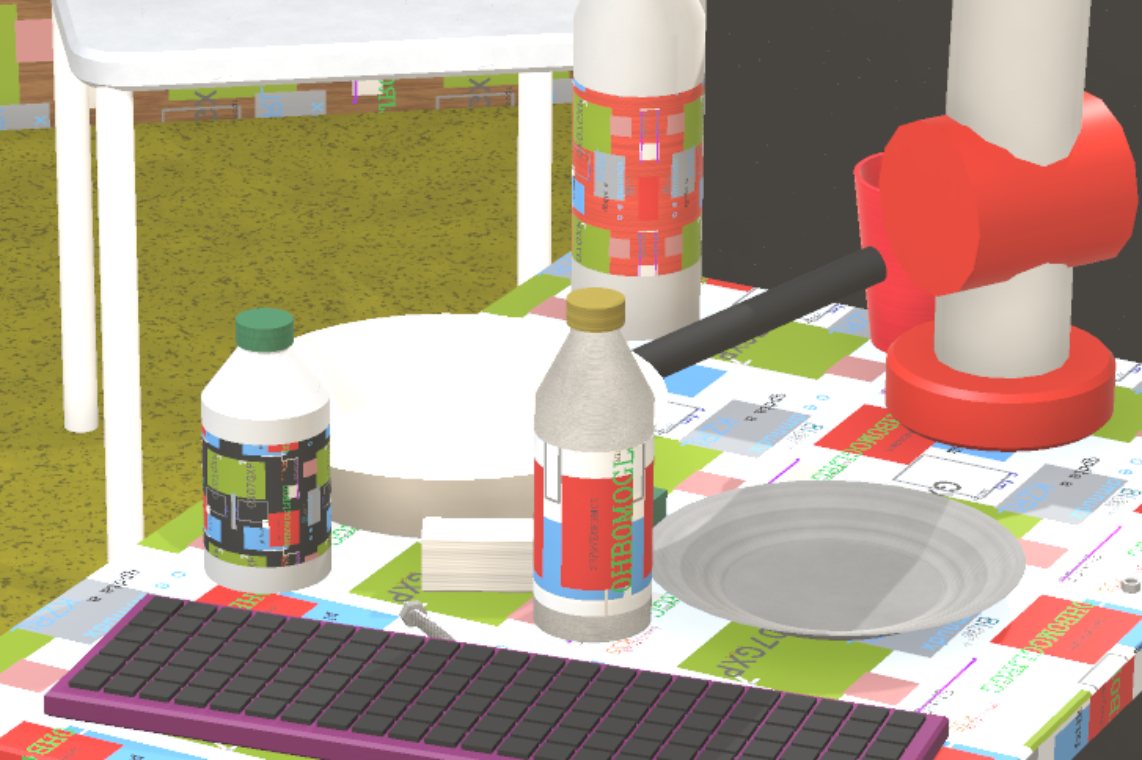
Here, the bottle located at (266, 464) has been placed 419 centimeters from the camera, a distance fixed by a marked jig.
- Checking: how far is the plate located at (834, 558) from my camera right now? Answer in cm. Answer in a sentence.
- It's 429 centimeters away.
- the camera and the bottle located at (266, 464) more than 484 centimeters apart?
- no
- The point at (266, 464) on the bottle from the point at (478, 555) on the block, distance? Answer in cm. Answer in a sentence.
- It comes to 17 centimeters.
